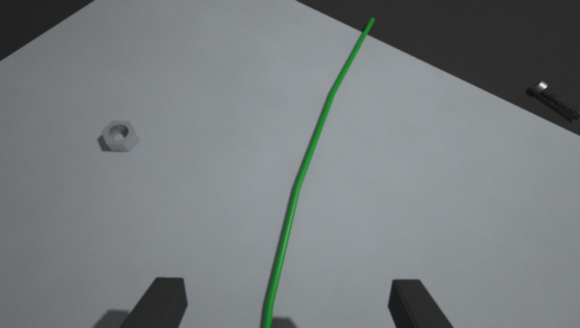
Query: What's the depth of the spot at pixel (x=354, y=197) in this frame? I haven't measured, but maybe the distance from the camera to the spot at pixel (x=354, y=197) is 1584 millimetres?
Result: I'd estimate 177 millimetres.
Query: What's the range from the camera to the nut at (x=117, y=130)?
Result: Somewhere near 165 millimetres.
